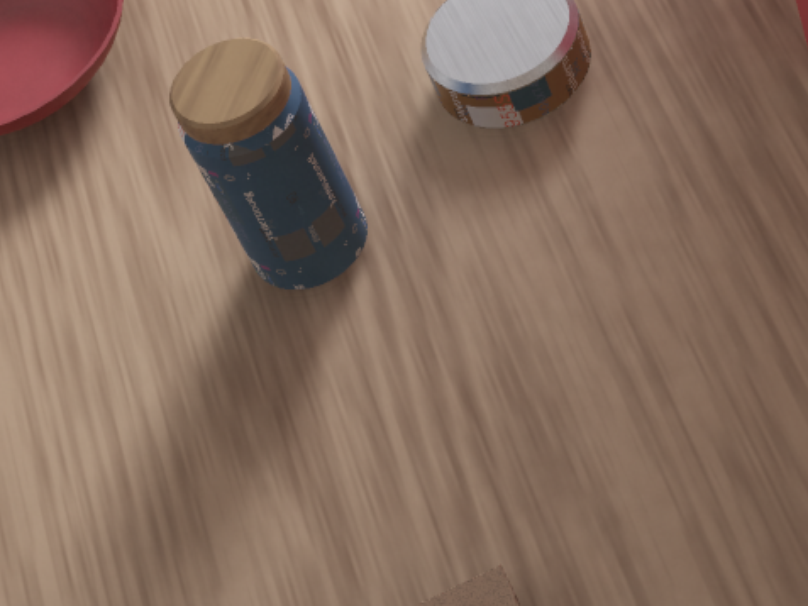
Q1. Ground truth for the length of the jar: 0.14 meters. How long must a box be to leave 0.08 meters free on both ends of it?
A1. 0.3 meters

